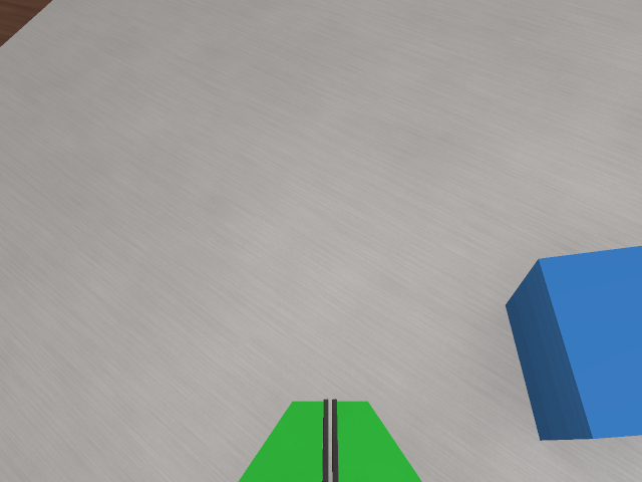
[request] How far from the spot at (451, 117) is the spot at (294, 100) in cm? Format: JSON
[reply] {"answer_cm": 6.7}
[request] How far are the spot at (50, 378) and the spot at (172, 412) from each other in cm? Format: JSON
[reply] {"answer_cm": 5}
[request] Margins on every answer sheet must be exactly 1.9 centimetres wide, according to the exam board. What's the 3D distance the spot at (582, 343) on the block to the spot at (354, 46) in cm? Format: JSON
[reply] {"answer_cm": 15.7}
